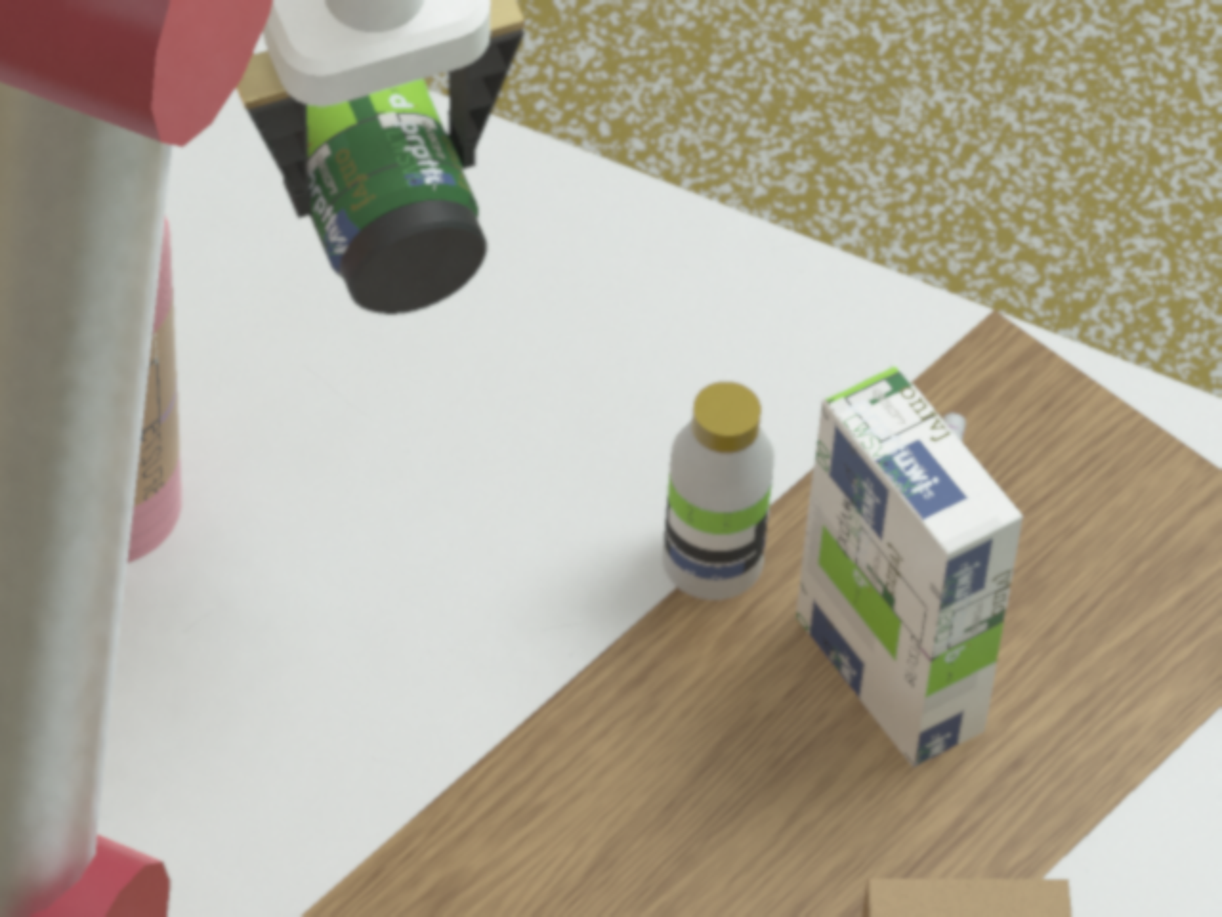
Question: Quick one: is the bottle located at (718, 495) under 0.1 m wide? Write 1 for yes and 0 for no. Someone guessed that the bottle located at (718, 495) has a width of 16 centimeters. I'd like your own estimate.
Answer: 1

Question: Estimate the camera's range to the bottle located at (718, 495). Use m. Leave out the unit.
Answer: 2.2

